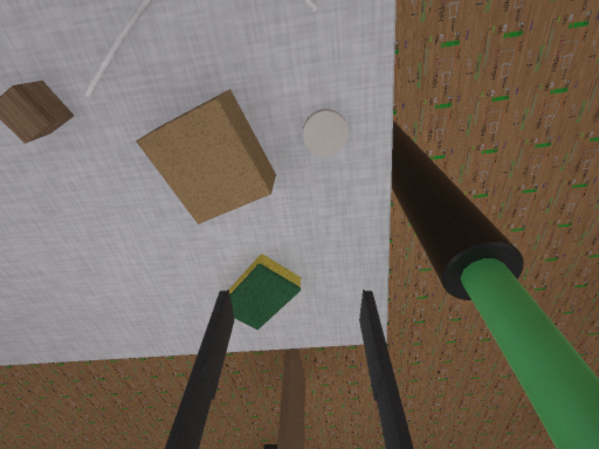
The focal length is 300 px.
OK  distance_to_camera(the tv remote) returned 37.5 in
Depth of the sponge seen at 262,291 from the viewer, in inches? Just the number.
14.5
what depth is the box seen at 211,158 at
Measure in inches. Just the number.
10.1
